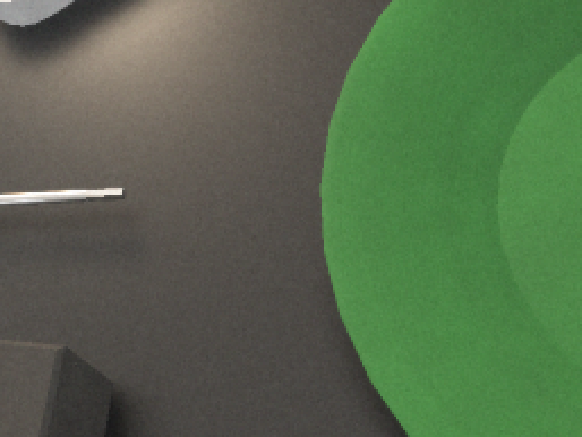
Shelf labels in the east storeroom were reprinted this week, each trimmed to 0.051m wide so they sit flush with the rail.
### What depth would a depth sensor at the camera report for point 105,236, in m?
That's 0.224m.

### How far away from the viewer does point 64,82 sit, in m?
Looks like 0.246m.

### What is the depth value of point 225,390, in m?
Close to 0.204m.

